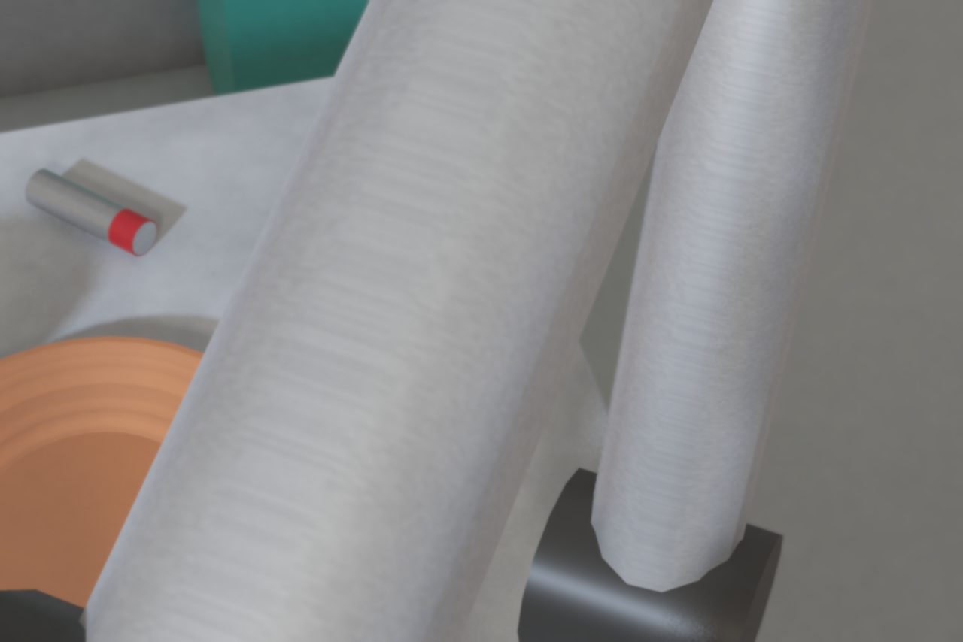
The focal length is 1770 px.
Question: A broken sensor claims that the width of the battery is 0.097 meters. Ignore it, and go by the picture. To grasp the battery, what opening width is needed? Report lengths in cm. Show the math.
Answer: Distance from the camera: about 80.9 cm
Opposite edges: (82, 229), (99, 195)
Size in the image = sqrt((99 - 82)^2 + (229 - 195)^2) = 38 px
Actual size = distance from the camera * size in the image / focal length = 80.9 * 38 / 1770 = 1.7 cm
